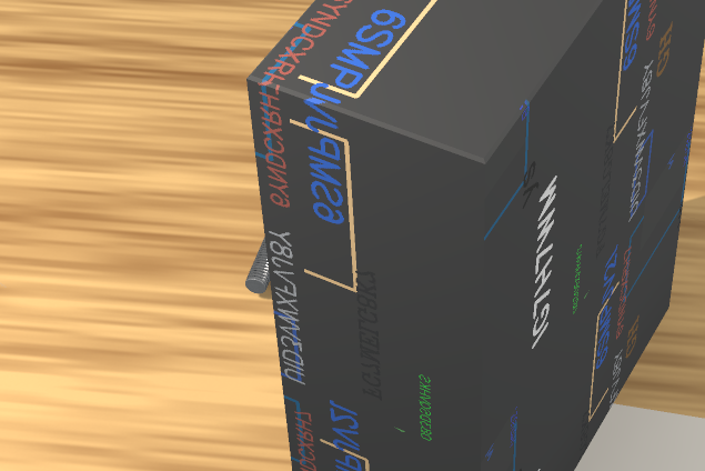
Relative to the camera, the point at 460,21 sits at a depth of 0.425 meters.
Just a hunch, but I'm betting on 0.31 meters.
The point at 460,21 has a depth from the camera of 0.425 meters.
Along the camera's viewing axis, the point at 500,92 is 0.408 meters out.
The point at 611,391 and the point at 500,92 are 0.204 meters apart.
